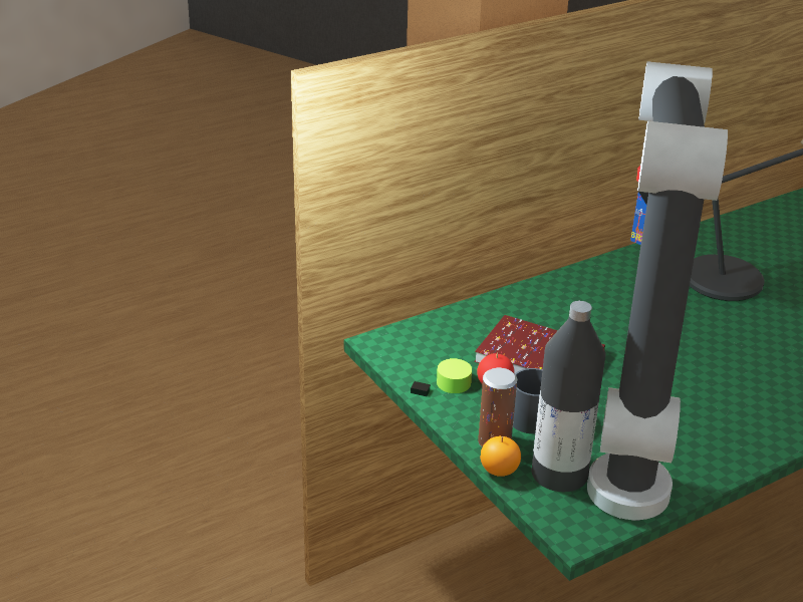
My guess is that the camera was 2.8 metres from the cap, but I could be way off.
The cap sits 2 metres from the camera.
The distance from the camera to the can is 1.8 metres.
